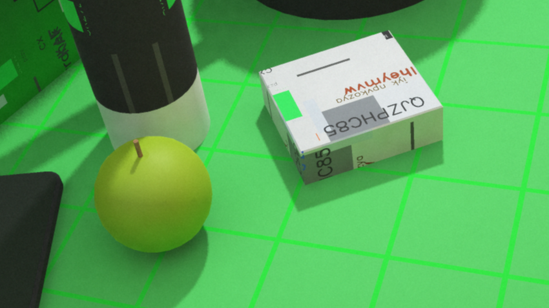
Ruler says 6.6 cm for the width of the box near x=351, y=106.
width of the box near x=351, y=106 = 6.6 cm
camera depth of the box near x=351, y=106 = 40 cm
